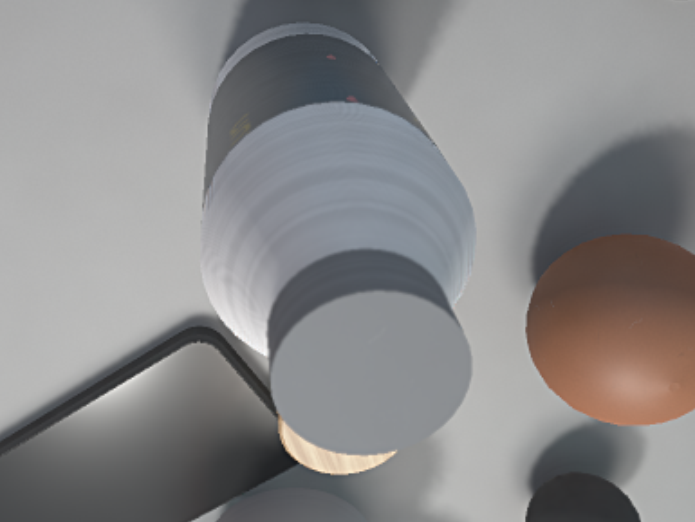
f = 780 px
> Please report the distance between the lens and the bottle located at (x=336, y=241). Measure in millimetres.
about 124mm
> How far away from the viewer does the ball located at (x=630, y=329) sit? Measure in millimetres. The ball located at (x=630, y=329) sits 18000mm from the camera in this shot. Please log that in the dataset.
I think there's been a mix-up: it looks like 216mm, not 18000mm.
